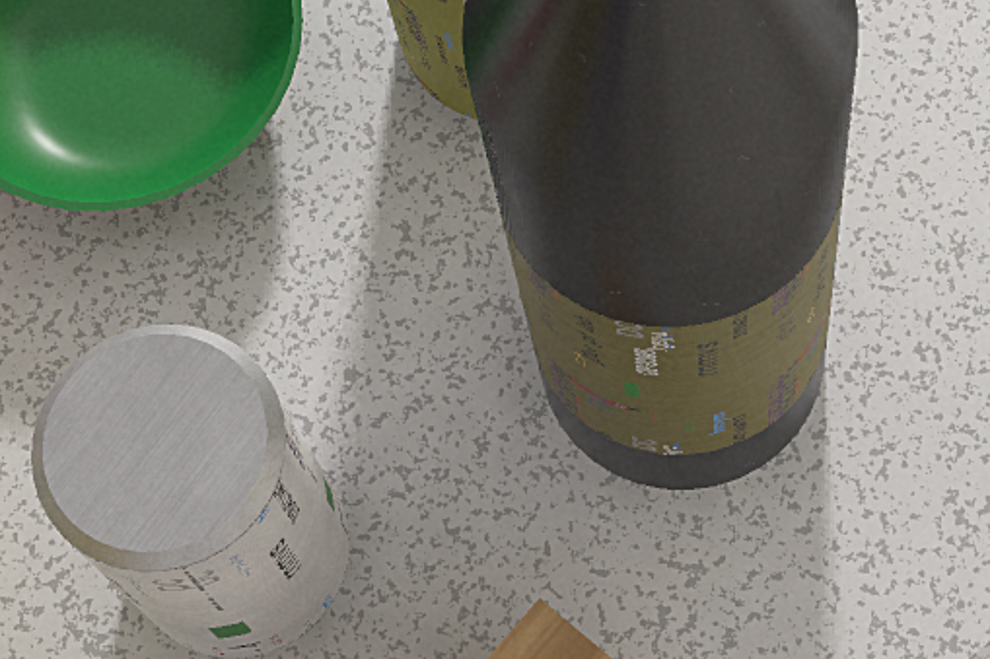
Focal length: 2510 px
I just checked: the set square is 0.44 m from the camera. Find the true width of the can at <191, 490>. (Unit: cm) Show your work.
Distance: about 64.5 cm
Endpoints: (109, 578), (282, 405)
Span in the image = sqrt((282 - 109)^2 + (578 - 405)^2) = 245 px
Physical span = distance * span in the image / focal length = 64.5 * 245 / 2510 = 6.3 cm
